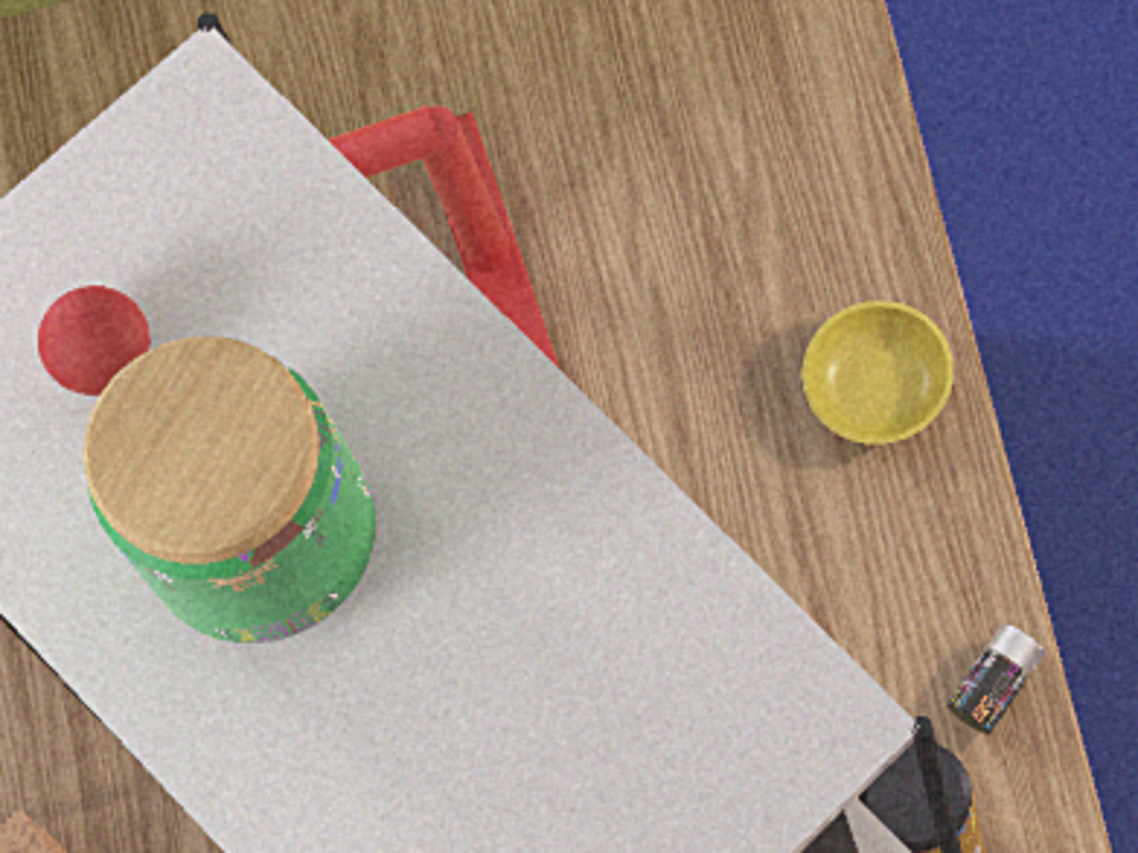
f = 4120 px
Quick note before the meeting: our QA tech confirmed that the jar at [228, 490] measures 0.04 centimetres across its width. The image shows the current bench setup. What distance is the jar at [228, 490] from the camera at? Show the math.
0.04 centimetres can't be right, so I'll go by the picture.
Actual span ~ 8.1 cm
Edge pixels: (126, 558), (329, 422)
Span in the image = sqrt((329 - 126)**2 + (558 - 422)**2) = 244 px
Distance = focal length * actual span / span in the image = 4120 * 8.1 / 244 = 136.8 cm
